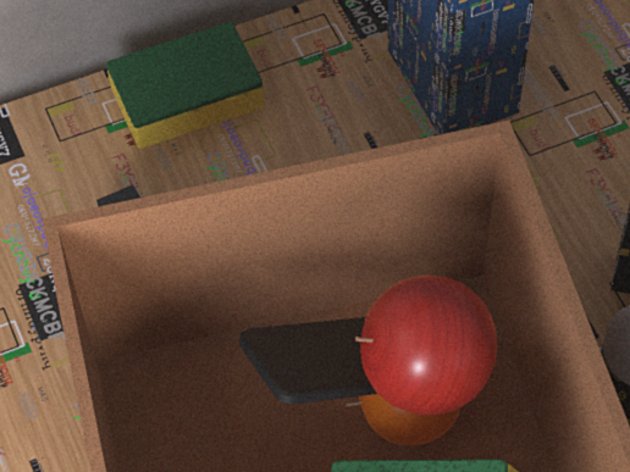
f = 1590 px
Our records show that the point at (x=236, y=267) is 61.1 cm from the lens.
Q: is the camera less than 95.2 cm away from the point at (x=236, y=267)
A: Yes
